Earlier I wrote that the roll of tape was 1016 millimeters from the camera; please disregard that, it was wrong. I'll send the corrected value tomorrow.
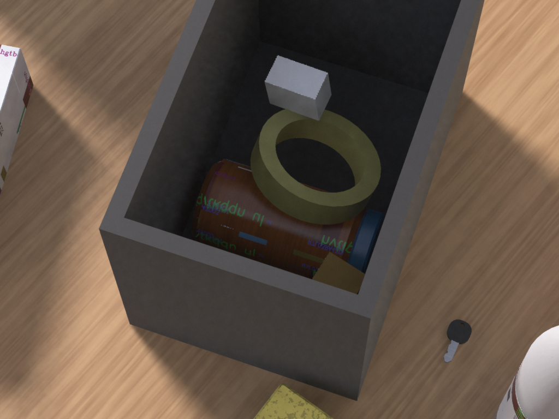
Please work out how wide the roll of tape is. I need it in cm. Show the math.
Depth ≈ 119.2 cm
Opposite edges: (259, 134), (370, 196)
Size in pixels = √((370 − 259)² + (196 − 134)²) = 127 px
Focal length ≈ 1500 px
Real size = depth × size in pixels ÷ focal length = 119.2 × 127 ÷ 1500 = 10.1 cm
